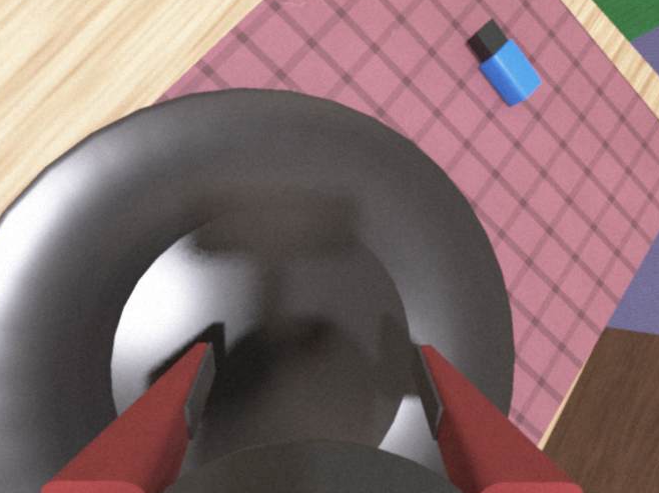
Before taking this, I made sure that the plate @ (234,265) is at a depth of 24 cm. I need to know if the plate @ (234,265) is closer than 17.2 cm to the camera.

no

